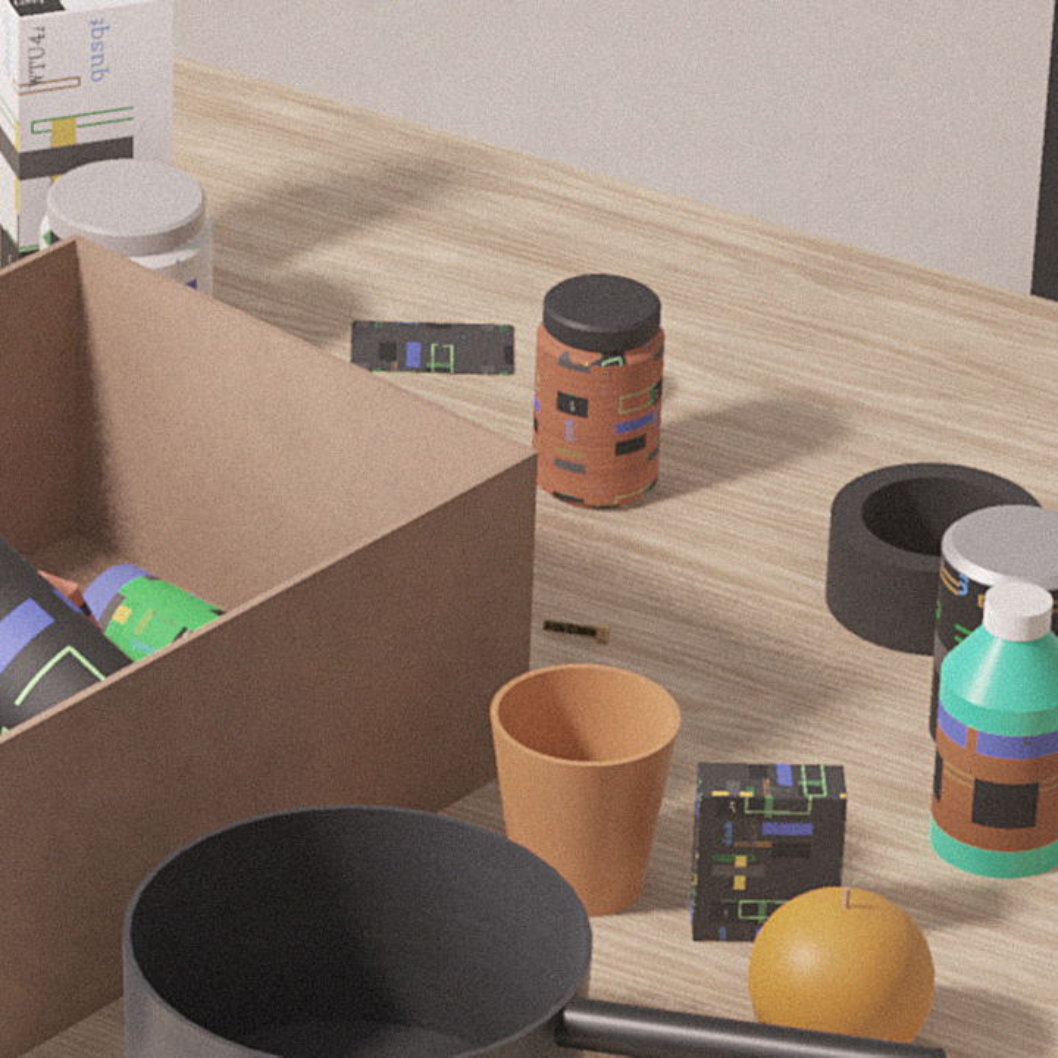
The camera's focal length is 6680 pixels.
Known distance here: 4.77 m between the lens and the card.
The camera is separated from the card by 4.77 m.
